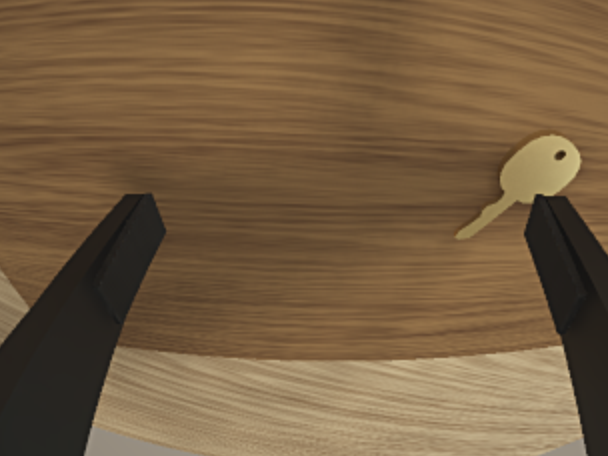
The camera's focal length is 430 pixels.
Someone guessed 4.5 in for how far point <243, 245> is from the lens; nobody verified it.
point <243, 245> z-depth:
5.8 in
